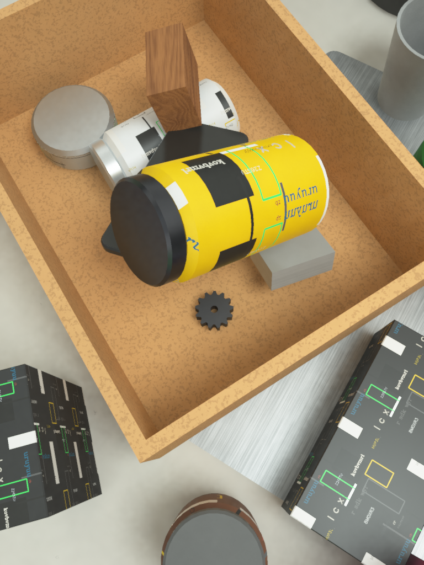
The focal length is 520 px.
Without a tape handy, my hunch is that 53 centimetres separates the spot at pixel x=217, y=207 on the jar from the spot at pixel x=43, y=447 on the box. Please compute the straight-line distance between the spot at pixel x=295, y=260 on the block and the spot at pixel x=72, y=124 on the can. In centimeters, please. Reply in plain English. Straight-line distance, the spot at pixel x=295, y=260 on the block to the spot at pixel x=72, y=124 on the can: 26 centimetres.
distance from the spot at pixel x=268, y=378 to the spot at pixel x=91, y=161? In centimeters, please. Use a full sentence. The Euclidean distance from the spot at pixel x=268, y=378 to the spot at pixel x=91, y=161 measures 30 centimetres.
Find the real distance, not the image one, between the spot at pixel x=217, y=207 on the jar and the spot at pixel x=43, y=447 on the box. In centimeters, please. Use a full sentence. The vector from the spot at pixel x=217, y=207 on the jar to the spot at pixel x=43, y=447 on the box has a length of 19 centimetres.
